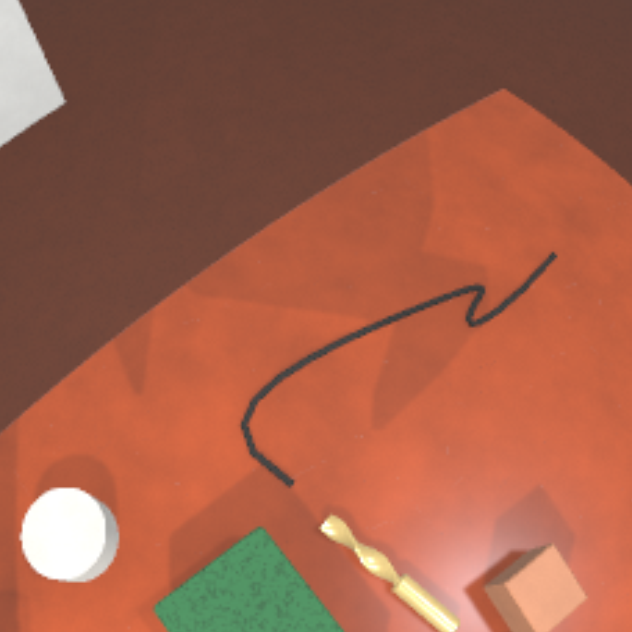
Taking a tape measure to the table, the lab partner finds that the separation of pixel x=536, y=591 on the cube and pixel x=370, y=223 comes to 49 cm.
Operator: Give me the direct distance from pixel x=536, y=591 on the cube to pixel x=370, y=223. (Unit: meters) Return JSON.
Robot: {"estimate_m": 0.49}
